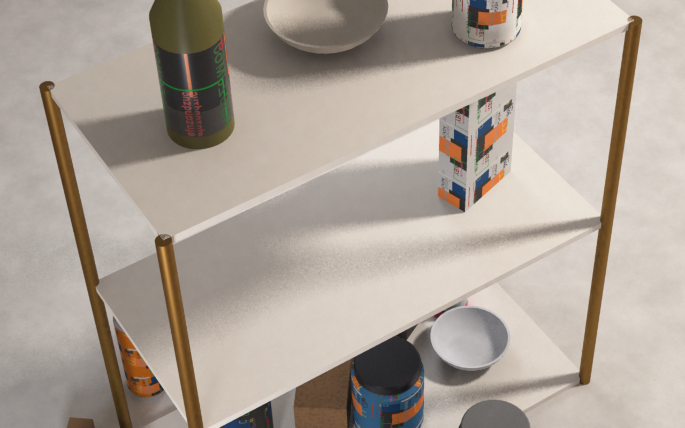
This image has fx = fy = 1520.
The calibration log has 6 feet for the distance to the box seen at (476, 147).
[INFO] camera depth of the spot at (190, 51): 5 feet
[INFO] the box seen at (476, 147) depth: 6 feet
